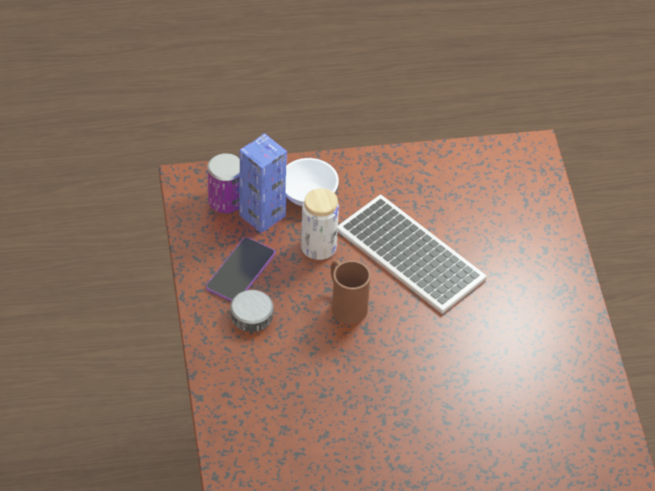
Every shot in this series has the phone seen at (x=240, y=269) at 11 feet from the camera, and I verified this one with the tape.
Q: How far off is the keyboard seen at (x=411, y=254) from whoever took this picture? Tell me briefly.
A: 11.1 feet.
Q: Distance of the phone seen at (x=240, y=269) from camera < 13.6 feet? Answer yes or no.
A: yes
